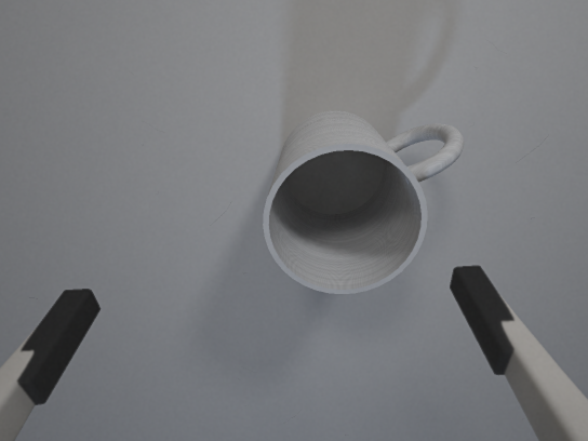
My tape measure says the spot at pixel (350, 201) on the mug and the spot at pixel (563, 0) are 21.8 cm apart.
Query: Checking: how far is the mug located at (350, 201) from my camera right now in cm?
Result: 33.9 cm.
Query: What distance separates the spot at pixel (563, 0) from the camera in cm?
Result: 27.3 cm.
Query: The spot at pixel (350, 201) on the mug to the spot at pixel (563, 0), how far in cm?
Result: 21.8 cm.
